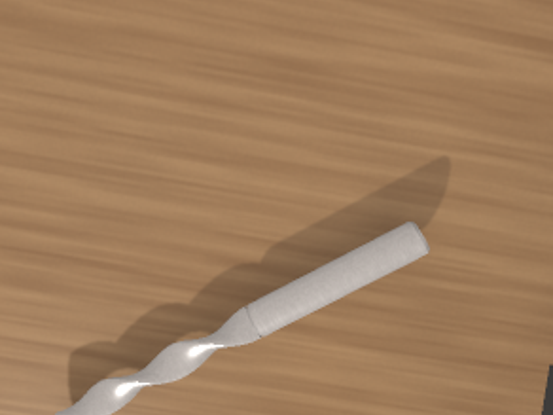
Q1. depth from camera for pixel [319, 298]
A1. It's roughly 13.3 cm from the lens.

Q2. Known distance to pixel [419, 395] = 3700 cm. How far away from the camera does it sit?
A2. That 3700 cm doesn't fit this picture. I'd estimate 15.2 cm.

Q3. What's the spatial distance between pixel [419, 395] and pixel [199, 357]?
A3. I get 4.6 cm.

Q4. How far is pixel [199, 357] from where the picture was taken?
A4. Estimated at 13.7 cm.

